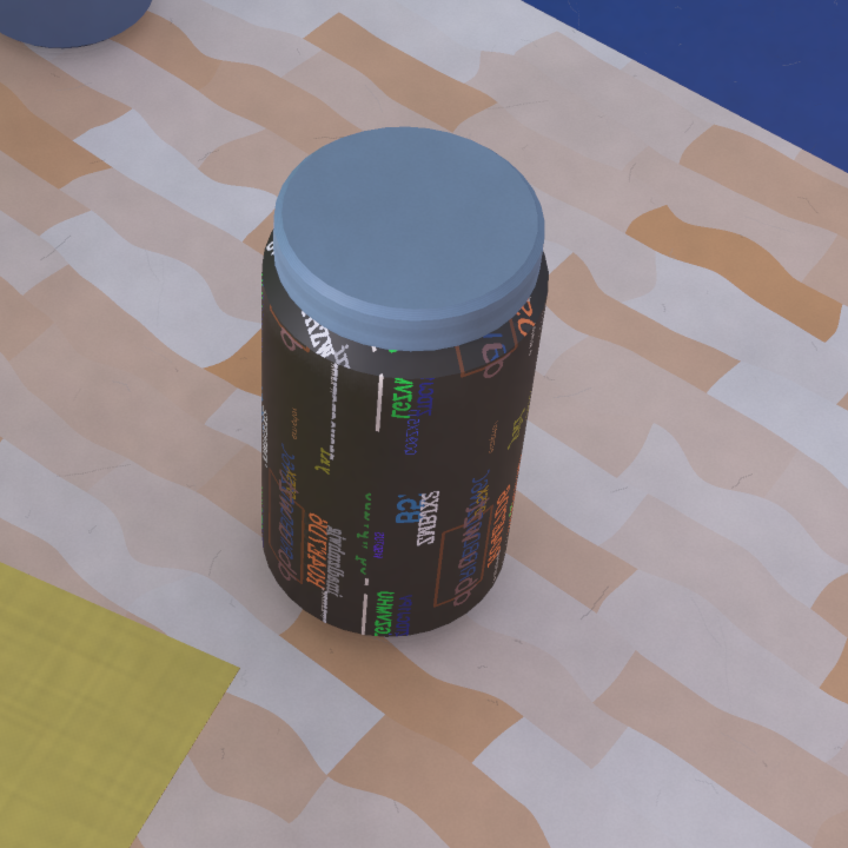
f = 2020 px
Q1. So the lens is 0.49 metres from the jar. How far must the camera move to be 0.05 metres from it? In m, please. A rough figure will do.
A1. Going by the figure you gave, it's 0.44 metres.

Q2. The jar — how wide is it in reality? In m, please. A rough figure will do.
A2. 0.07 metres wide.

